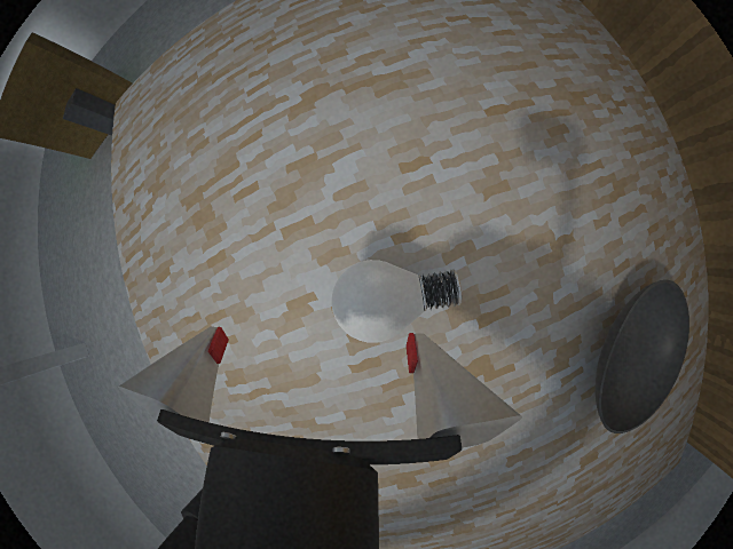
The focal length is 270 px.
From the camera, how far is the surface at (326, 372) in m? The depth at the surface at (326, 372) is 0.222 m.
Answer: The surface at (326, 372) sits 0.222 m from the camera.
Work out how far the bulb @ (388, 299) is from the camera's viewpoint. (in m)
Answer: Relative to the camera, the bulb @ (388, 299) sits at a depth of 0.156 m.
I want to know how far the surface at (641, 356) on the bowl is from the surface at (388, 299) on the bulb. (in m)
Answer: Between the surface at (641, 356) on the bowl and the surface at (388, 299) on the bulb, the distance is 0.307 m.
